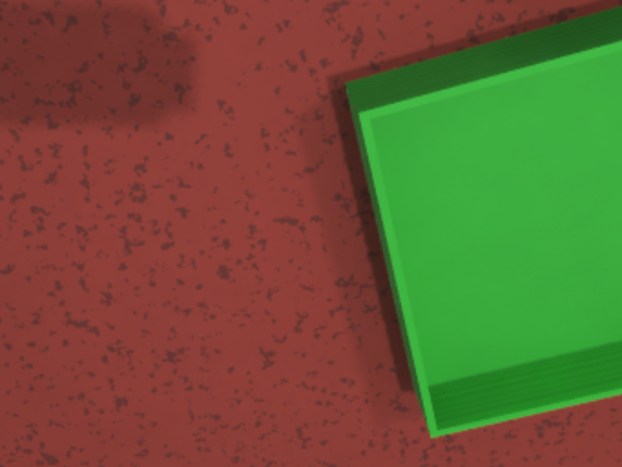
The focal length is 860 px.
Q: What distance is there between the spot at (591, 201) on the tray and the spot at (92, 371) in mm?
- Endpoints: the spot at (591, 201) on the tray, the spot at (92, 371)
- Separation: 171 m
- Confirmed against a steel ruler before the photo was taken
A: I think there's been a mix-up: it looks like 171 millimetres, not 171 m.
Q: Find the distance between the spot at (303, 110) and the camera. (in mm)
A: The camera is 252 millimetres from the spot at (303, 110).
